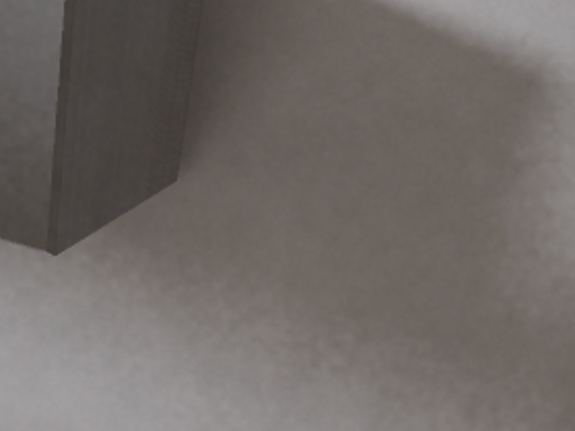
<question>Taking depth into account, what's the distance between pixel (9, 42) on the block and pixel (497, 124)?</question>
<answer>114 millimeters.</answer>
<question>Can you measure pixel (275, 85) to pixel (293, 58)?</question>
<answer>9 millimeters.</answer>
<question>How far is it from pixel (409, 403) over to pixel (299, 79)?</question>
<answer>108 millimeters.</answer>
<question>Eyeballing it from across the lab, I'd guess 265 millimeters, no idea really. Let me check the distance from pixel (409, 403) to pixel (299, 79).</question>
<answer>108 millimeters.</answer>
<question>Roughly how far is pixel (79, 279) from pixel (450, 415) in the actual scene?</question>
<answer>127 millimeters.</answer>
